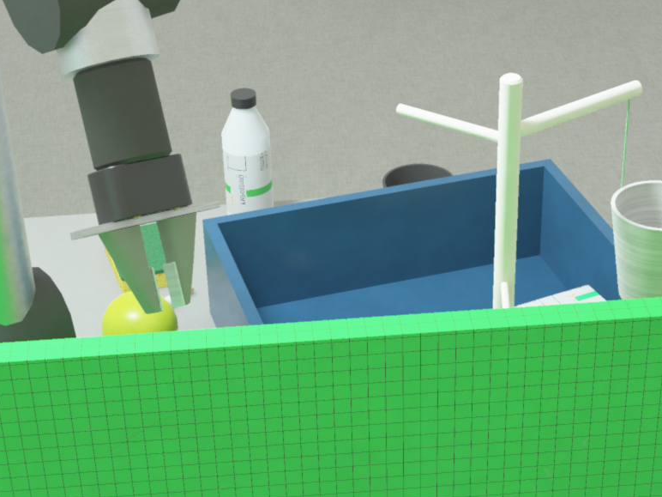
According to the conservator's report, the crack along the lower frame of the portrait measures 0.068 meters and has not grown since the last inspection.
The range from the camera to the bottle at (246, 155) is 1.839 meters.
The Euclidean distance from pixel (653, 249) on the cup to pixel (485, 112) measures 2.701 meters.
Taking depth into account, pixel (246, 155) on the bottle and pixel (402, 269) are 0.232 meters apart.
